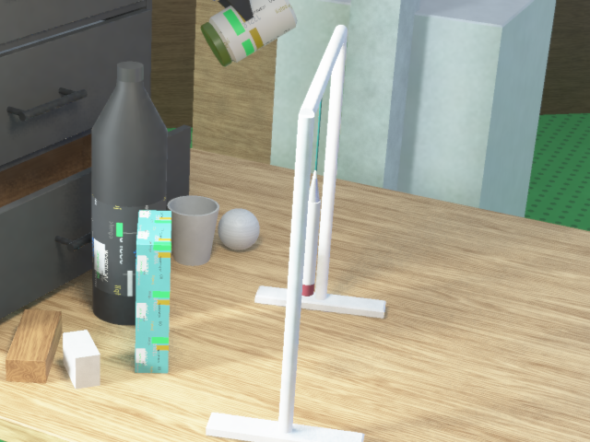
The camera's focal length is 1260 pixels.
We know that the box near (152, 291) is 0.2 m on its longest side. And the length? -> 0.2 m, as you mentioned.
